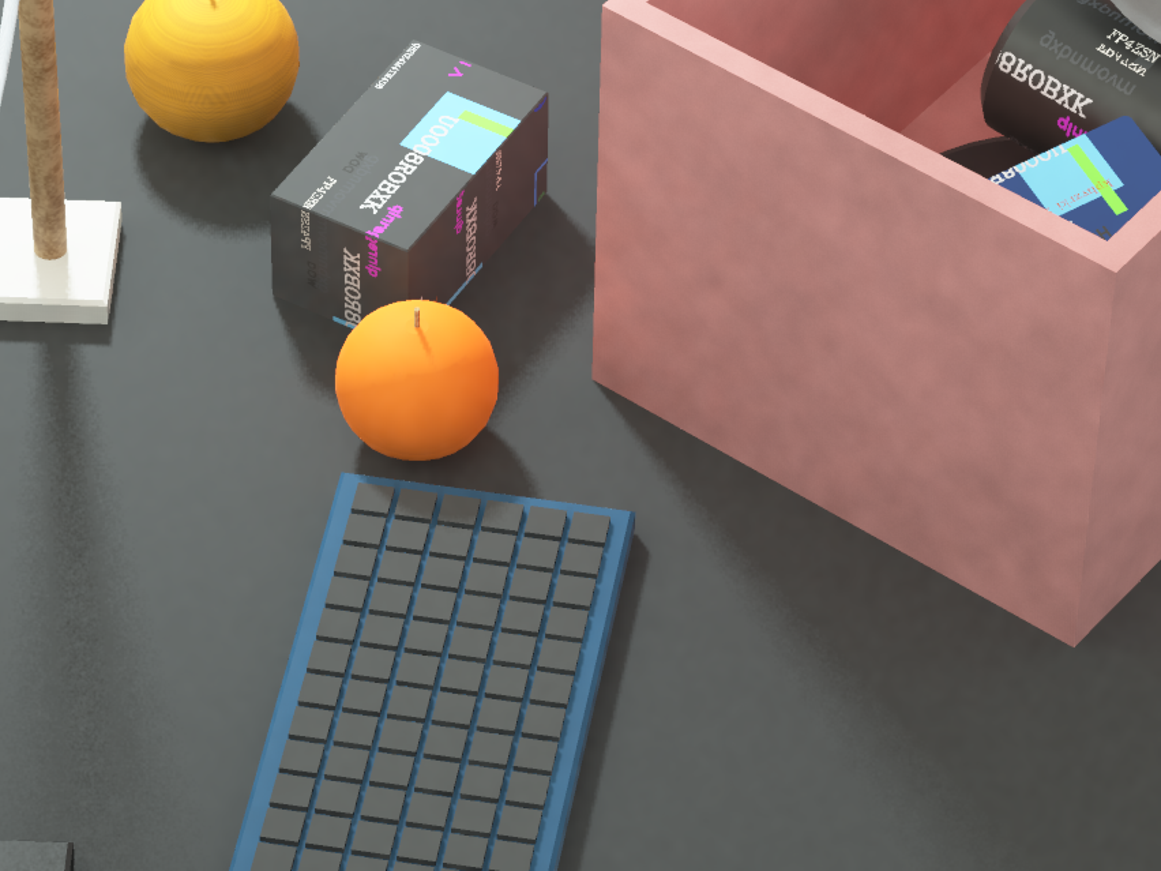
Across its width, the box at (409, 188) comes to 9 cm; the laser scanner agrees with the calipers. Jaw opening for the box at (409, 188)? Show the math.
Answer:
Actual size = 9.0 cm (given)
So the width is 9.0 cm.
